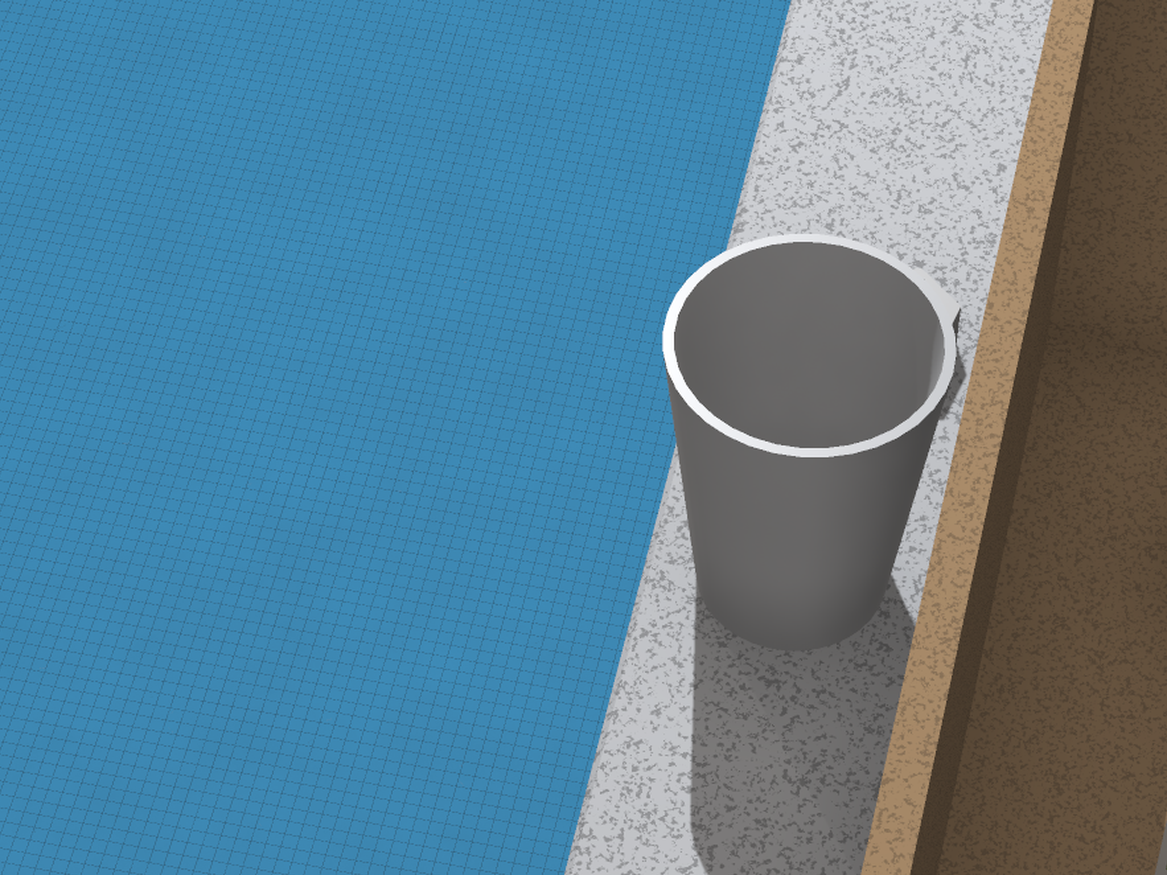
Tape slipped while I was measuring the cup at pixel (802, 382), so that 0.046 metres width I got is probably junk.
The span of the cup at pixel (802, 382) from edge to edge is 0.072 metres.
